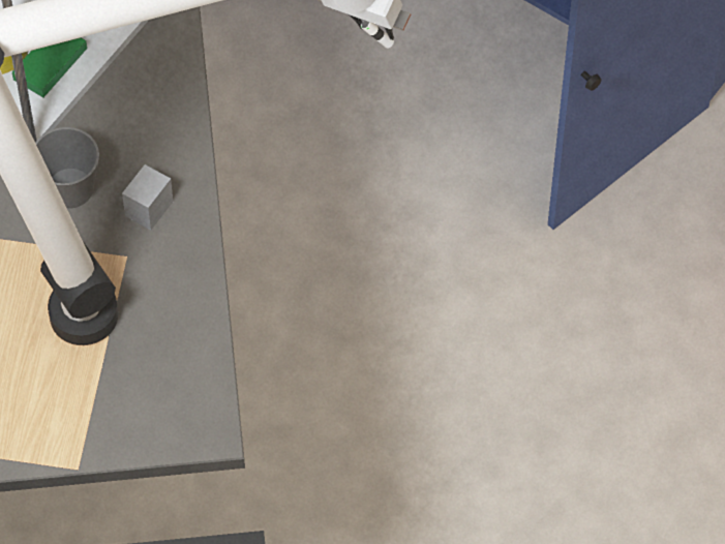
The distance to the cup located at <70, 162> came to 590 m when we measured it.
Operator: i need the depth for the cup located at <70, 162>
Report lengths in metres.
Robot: I think there's been a mix-up: it looks like 3.81 m, not 590 m.
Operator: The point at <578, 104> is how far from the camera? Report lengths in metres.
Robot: 4.51 m.
